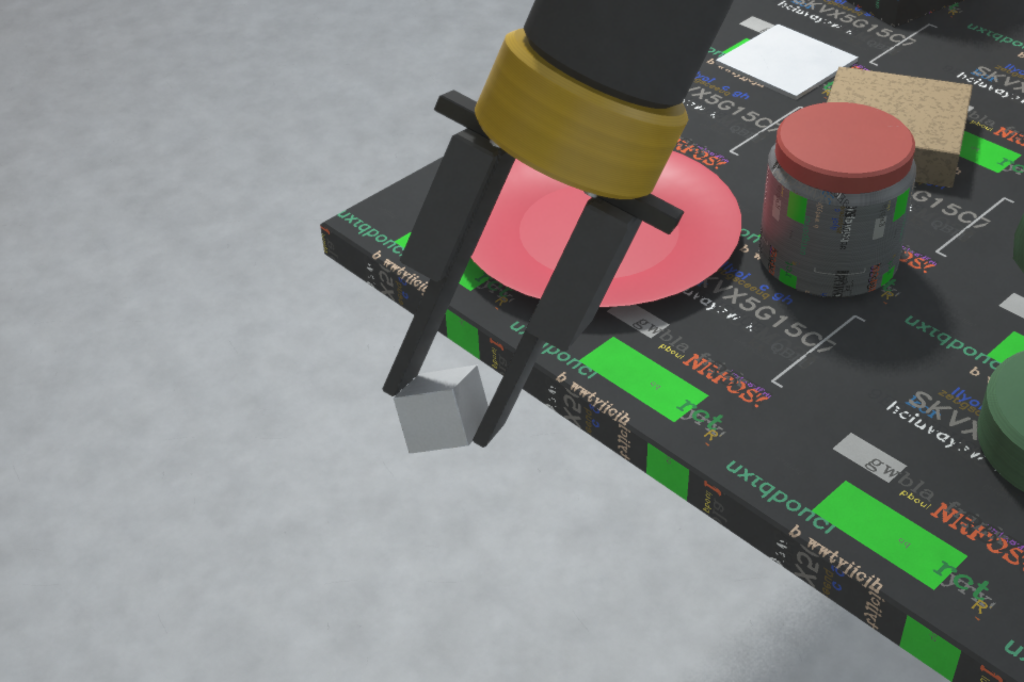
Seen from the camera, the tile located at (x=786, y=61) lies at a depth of 108 cm.
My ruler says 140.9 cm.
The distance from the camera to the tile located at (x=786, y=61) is 140.9 cm.
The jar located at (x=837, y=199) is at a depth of 106.2 cm.
